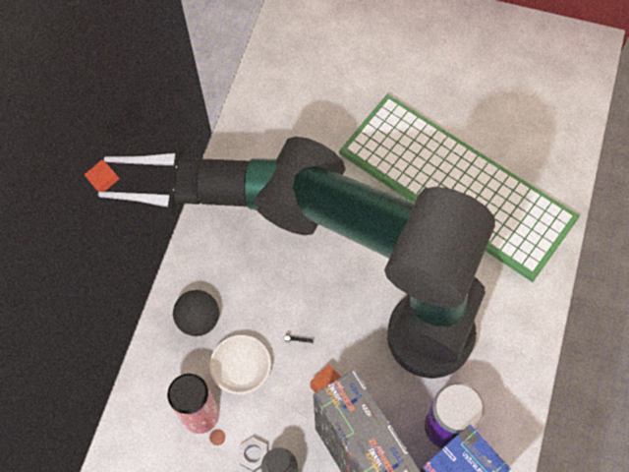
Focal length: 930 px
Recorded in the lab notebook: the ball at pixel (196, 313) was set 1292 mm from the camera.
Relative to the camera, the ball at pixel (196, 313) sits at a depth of 1292 mm.
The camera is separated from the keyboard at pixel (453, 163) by 1432 mm.
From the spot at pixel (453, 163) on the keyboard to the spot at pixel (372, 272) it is 216 mm.
